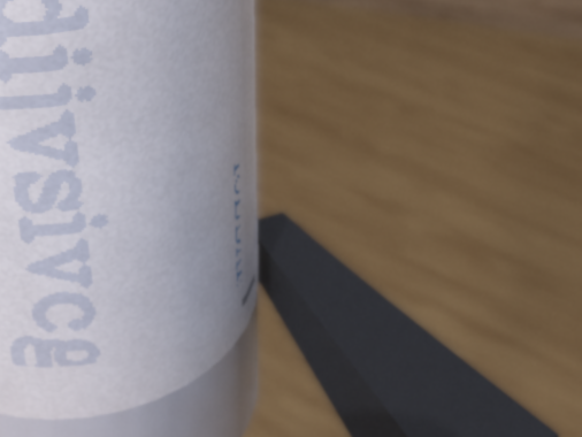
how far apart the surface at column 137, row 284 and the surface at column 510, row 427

~2.1 in

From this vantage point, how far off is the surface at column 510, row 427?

About 7.9 in from the camera.

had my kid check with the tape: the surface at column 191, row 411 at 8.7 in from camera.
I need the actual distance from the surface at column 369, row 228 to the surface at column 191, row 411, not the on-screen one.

73.8 in

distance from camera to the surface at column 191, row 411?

I'll go with the given 8.7 in.

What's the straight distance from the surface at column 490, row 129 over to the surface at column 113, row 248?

I get 82.7 in.

